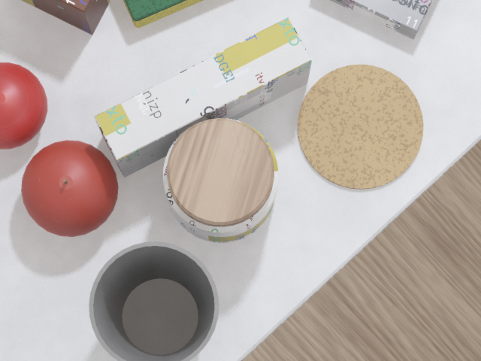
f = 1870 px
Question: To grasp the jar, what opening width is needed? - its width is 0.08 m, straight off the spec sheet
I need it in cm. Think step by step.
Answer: True size = 8.0 cm (from the question)
So the width is 8.0 cm.
